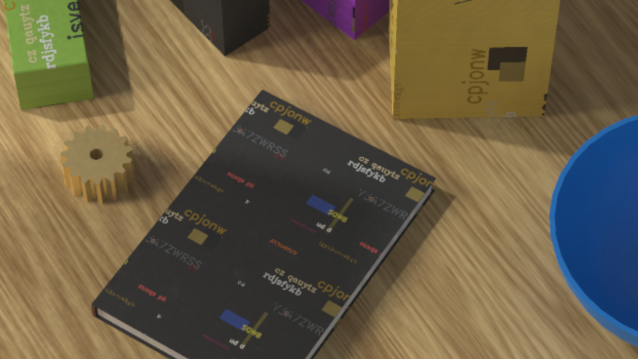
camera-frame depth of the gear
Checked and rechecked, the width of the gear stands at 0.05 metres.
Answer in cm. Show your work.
Physical size ≈ 5.0 cm, as given
Opposite edges: (63, 169), (132, 159)
Size in pixels = √((132 − 63)² + (169 − 159)²) = 70 px
Focal length ≈ 2260 px
Depth = focal length × physical size ÷ size in pixels = 2260 × 5.0 ÷ 70 = 161.4 cm
